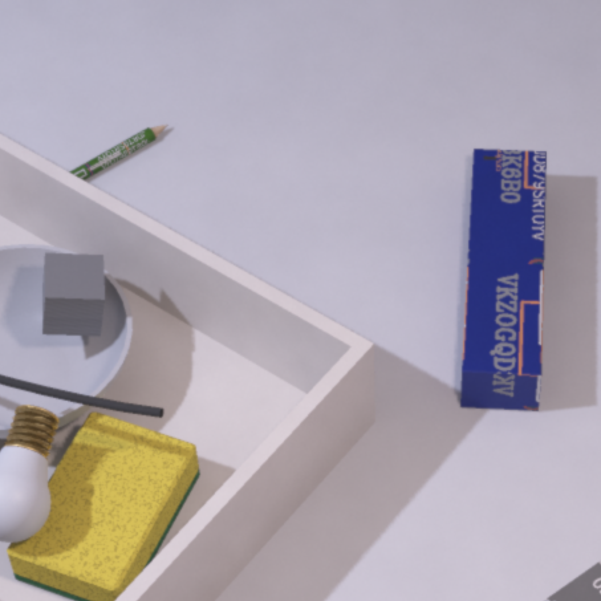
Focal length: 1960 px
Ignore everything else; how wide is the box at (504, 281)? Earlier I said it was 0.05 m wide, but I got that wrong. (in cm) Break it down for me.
Distance ≈ 118.9 cm
Opposite edges: (467, 277), (543, 281)
Size in pixels = √((543 − 467)² + (281 − 277)²) = 76 px
Real size = distance × size in pixels / focal length = 118.9 × 76 / 1960 = 4.6 cm
